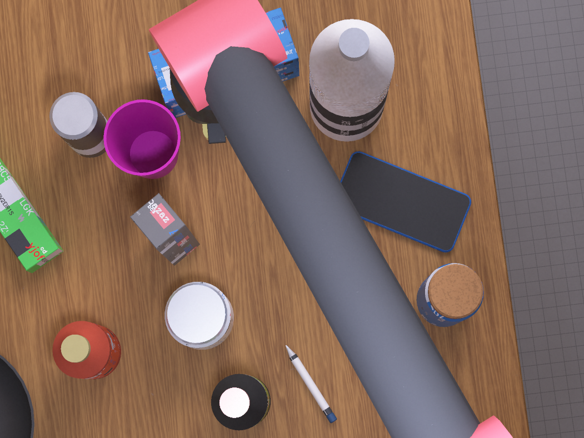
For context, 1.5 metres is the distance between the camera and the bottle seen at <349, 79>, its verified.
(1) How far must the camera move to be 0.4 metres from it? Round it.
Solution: That comes to 1.1 metres.
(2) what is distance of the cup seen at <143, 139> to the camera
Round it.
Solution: The camera is 1.8 metres from the cup seen at <143, 139>.
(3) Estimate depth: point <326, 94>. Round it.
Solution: Depth: 1.5 metres.
